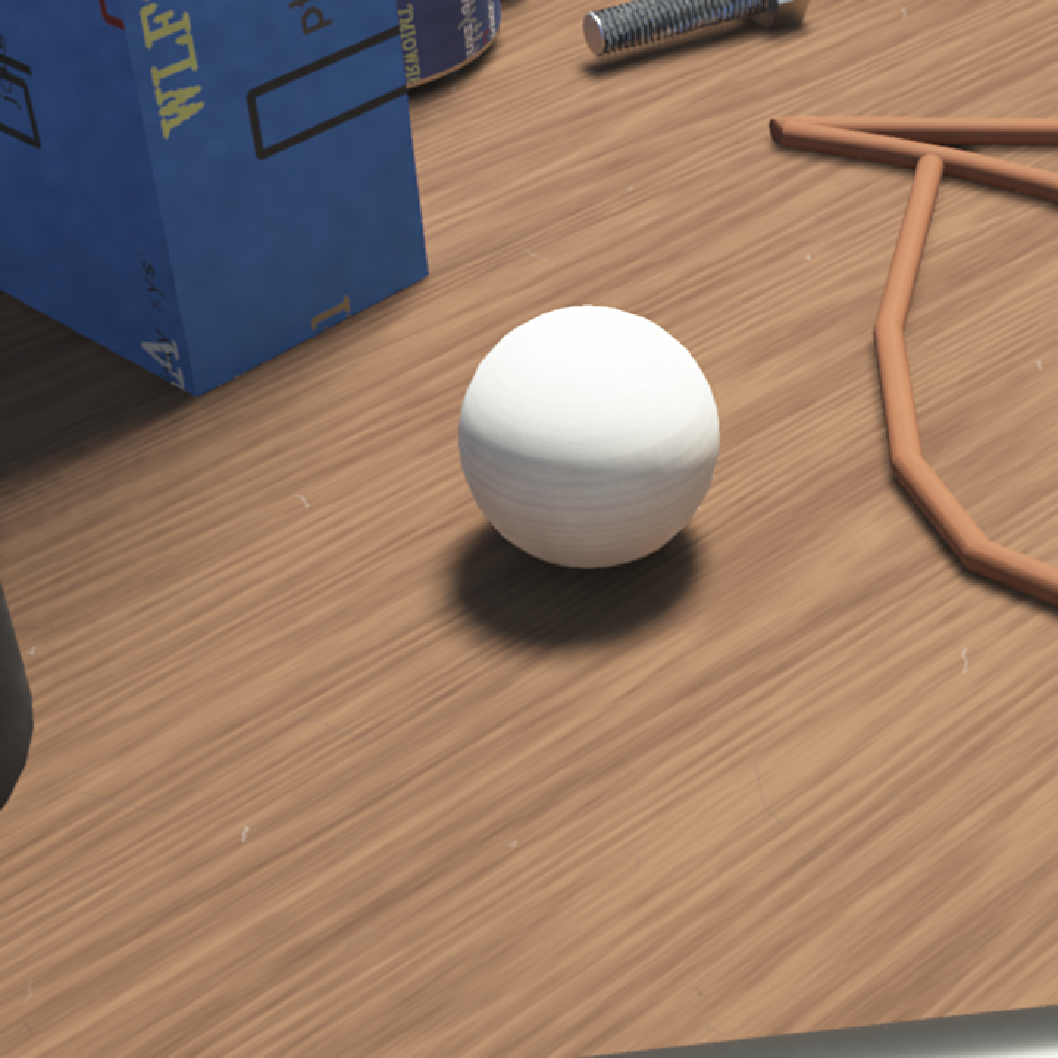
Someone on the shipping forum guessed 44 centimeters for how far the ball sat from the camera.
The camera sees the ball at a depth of 33.1 centimeters.
